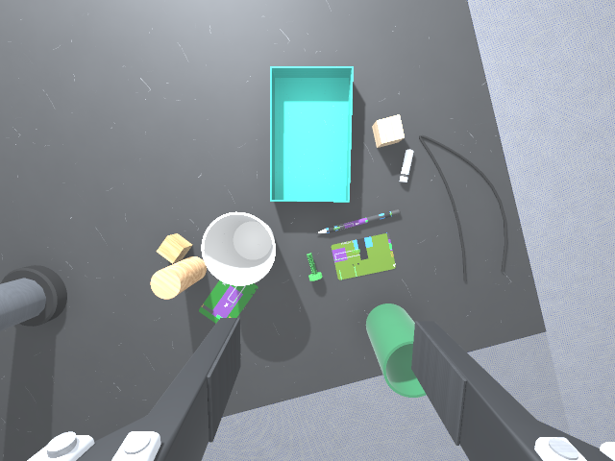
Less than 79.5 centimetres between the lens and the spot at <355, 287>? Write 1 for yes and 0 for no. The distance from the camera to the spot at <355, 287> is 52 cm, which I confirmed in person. 1.
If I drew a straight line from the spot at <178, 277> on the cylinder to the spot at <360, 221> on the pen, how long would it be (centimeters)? Approximately 30.8 centimetres.
